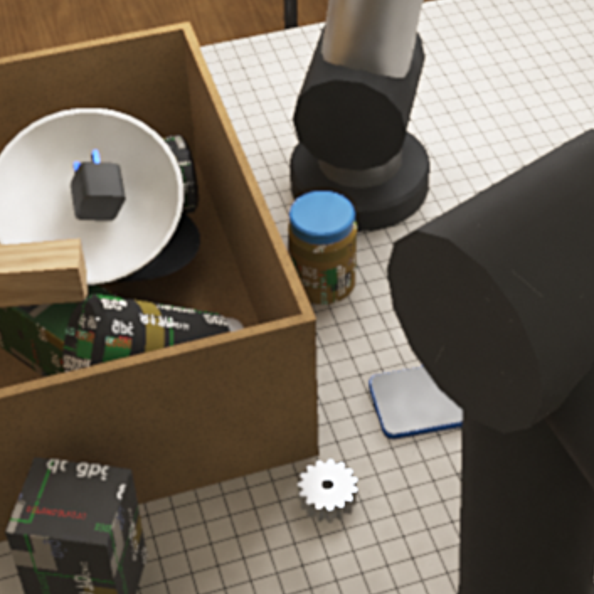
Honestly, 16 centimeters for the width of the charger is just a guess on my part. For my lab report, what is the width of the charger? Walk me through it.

Distance from the camera: about 115.7 cm
Edges: (70, 191), (122, 182)
Apparent span = sqrt((122 - 70)^2 + (191 - 182)^2) = 53 px
Focal length: about 1350 px
True span = distance from the camera * apparent span / focal length = 115.7 * 53 / 1350 = 4.5 cm
